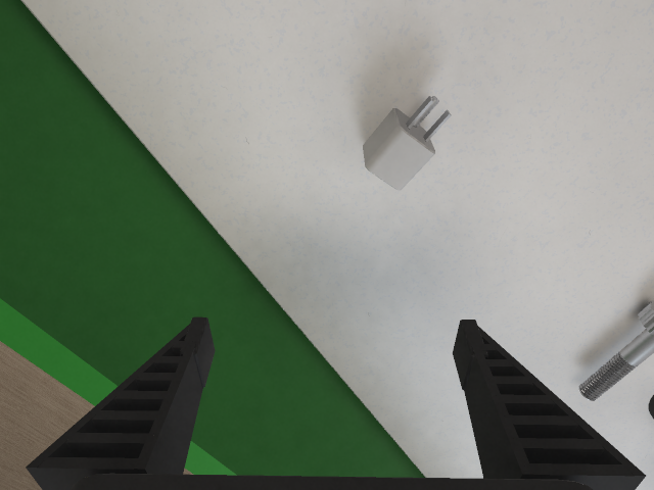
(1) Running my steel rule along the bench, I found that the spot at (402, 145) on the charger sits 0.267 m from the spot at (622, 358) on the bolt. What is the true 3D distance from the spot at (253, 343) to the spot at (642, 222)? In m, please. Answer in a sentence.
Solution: As the crow flies, the spot at (253, 343) to the spot at (642, 222) is 0.274 m.
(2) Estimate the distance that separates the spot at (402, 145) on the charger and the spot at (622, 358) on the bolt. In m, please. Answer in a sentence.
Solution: The Euclidean distance from the spot at (402, 145) on the charger to the spot at (622, 358) on the bolt measures 0.267 m.
